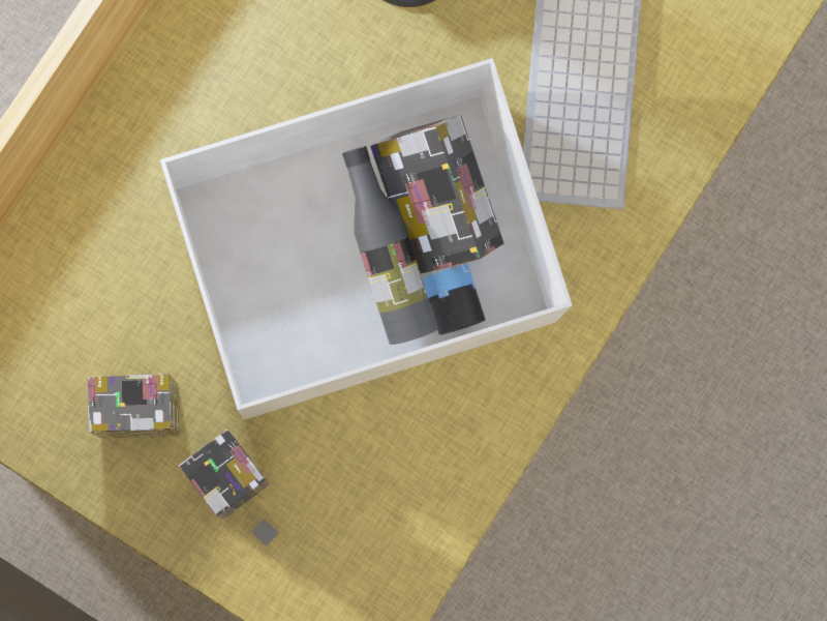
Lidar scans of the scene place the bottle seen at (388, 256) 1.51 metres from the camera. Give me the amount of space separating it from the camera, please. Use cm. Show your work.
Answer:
Depth ≈ 151.0 cm, as given
So the depth is 151.0 cm.
